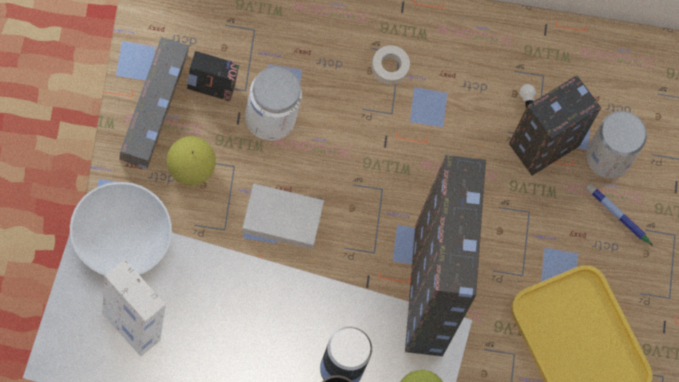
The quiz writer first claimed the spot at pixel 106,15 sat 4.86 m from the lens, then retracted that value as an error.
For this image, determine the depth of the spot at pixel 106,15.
roughly 4.69 m
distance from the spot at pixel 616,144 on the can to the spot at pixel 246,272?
roughly 0.6 m
